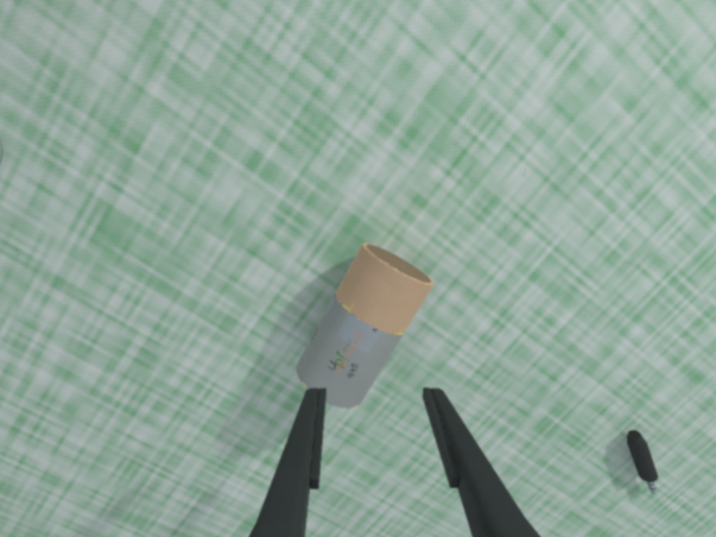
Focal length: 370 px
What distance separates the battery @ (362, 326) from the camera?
about 14 centimeters

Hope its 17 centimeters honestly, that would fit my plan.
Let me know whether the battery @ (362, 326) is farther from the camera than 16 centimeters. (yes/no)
no

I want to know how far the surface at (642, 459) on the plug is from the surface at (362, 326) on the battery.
about 18 centimeters

